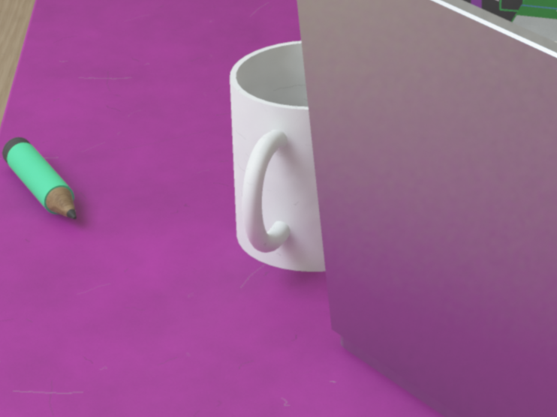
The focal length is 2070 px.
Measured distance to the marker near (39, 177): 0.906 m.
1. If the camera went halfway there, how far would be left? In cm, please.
45.3 centimeters.
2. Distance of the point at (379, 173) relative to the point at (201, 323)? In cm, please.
12.8 centimeters.
